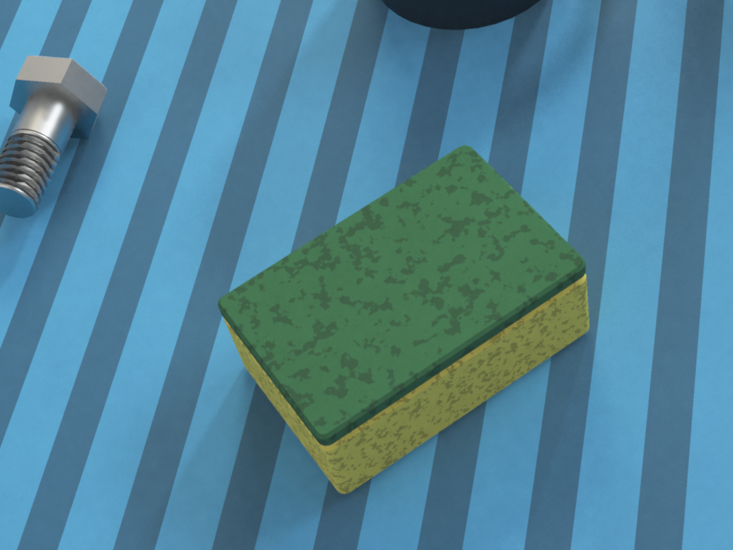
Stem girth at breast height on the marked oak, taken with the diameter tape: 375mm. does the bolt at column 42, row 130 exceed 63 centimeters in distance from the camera Nope.
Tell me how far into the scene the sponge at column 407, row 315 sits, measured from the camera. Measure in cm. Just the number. 42.3
